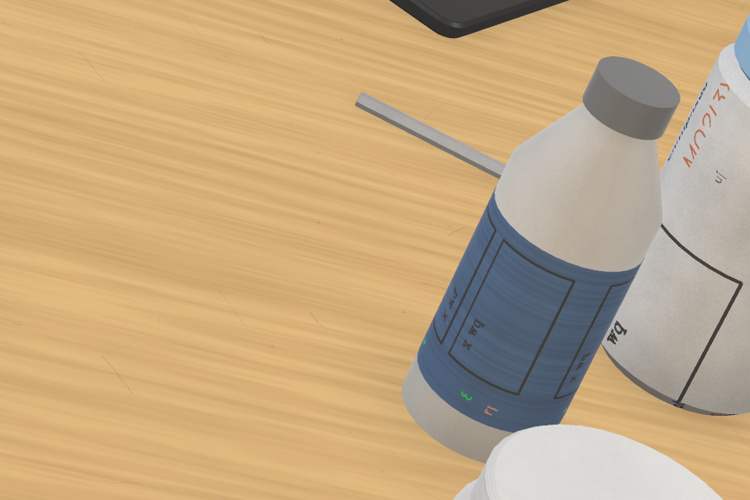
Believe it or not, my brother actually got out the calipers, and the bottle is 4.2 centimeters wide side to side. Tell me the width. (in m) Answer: 0.042 m
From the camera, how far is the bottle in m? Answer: 0.735 m
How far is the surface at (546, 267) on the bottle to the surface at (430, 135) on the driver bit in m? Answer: 0.172 m
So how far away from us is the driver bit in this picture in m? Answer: 0.899 m
